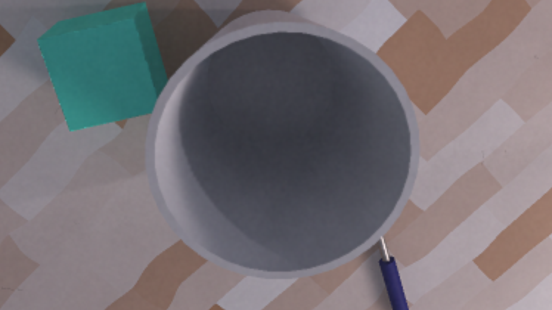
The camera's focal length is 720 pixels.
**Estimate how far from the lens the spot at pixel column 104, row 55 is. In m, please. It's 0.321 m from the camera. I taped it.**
0.321 m

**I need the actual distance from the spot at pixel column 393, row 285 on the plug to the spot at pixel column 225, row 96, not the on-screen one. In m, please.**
0.146 m

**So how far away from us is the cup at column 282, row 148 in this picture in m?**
0.374 m

